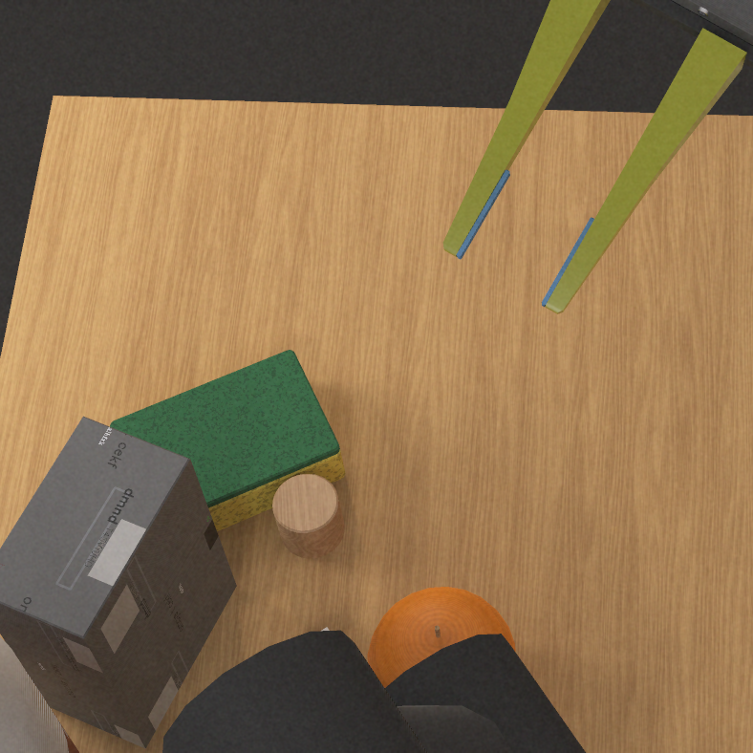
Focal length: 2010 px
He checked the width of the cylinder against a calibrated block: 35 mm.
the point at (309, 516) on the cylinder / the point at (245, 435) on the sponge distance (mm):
62
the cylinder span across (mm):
35
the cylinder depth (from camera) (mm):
1097
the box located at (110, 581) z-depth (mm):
947
